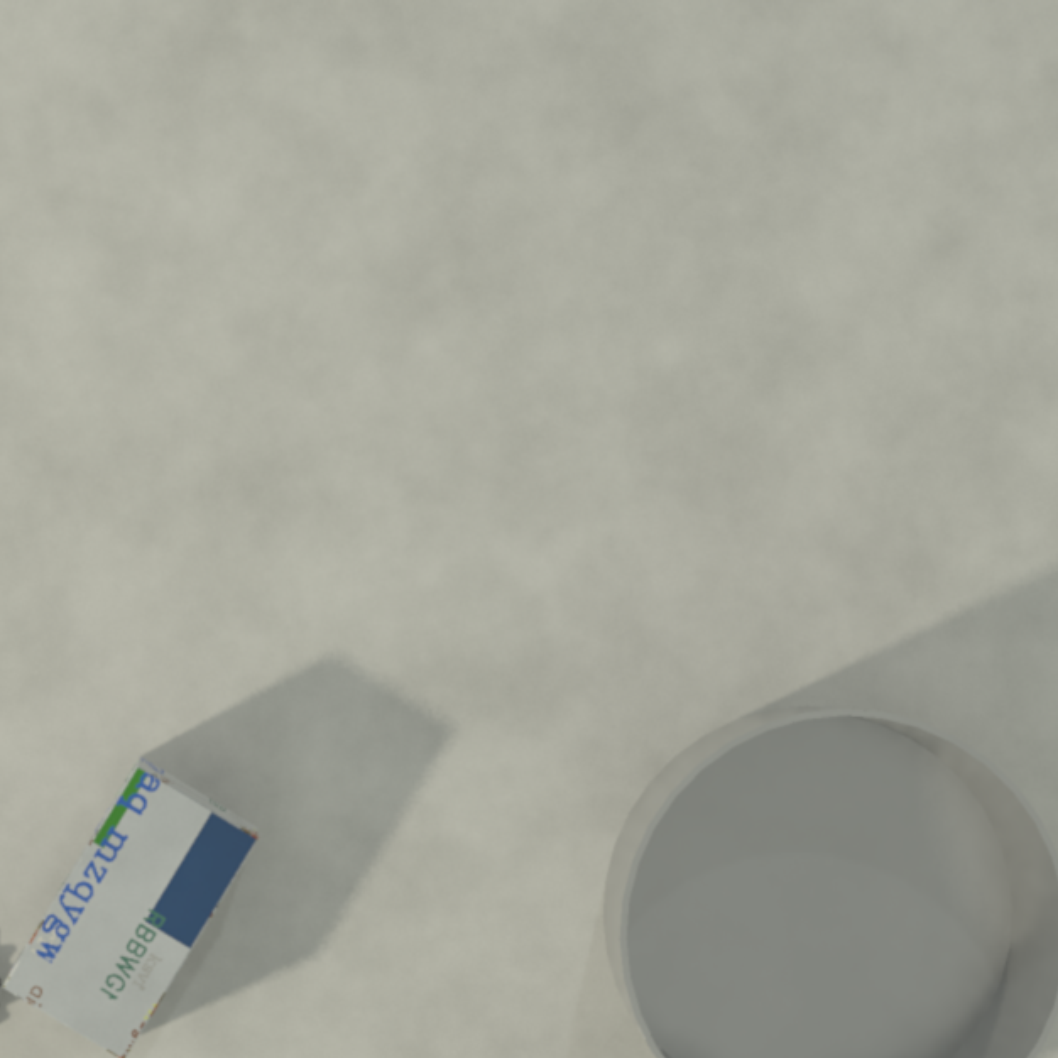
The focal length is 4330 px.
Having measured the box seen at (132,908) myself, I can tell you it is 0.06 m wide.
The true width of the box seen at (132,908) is 0.06 m.
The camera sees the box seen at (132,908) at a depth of 1.83 m.
